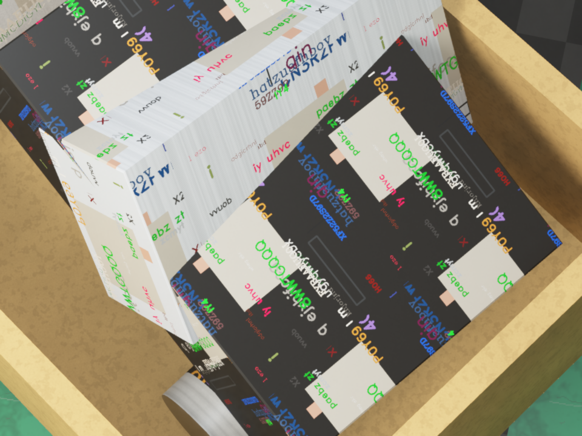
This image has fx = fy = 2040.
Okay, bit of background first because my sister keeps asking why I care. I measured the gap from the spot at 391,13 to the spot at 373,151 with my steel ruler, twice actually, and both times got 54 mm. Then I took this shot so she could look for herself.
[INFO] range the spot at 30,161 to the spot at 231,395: 187 mm
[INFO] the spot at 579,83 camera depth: 925 mm
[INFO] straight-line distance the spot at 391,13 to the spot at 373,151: 54 mm
